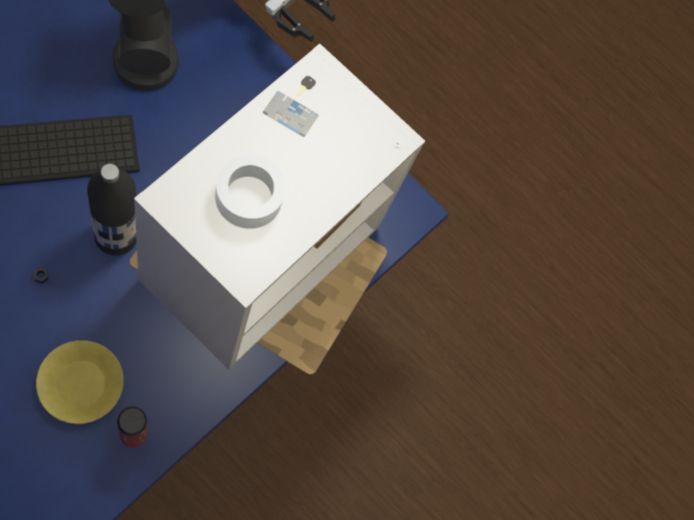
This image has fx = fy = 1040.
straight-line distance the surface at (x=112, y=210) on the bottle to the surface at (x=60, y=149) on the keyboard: 33 centimeters
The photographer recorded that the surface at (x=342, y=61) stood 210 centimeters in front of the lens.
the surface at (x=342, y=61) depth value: 210 centimeters
